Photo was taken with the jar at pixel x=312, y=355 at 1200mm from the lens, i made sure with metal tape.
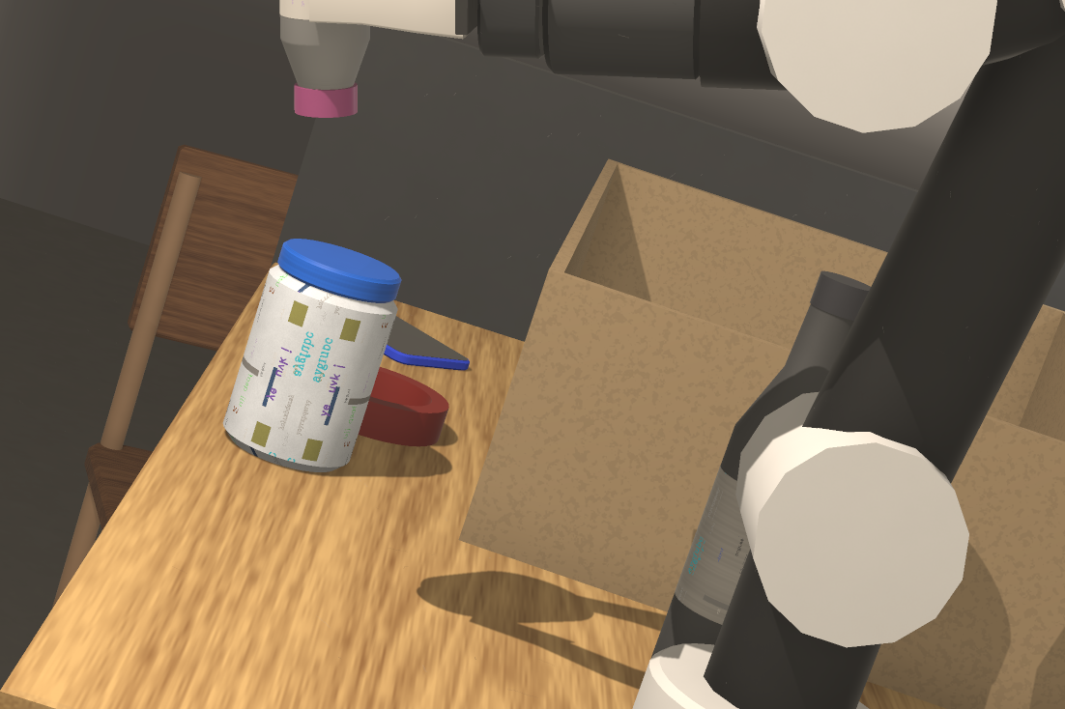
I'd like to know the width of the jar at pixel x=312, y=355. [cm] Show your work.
Depth ≈ 120.0 cm (from the question)
Opposite edges: (249, 337), (376, 376)
Size in pixels = √((376 − 249)² + (376 − 337)²) = 133 px
Focal length ≈ 2280 px
True size = depth × size in pixels / focal length = 120.0 × 133 / 2280 = 7.0 cm
